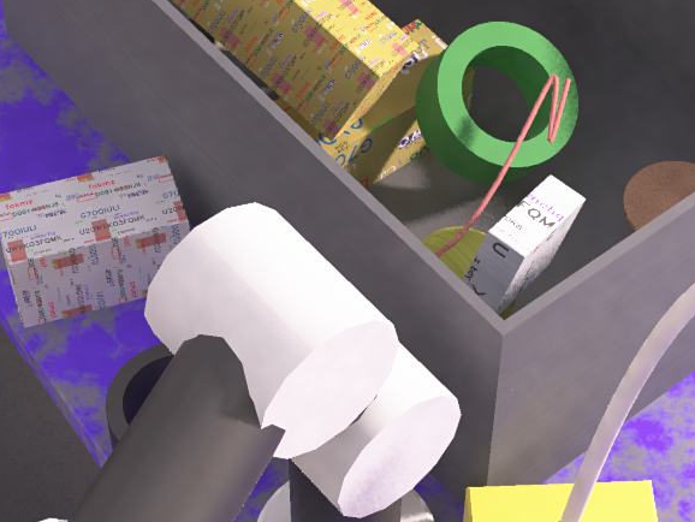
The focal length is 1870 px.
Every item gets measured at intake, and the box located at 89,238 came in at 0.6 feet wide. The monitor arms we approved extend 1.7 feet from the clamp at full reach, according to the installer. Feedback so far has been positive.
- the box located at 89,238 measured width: 0.6 feet
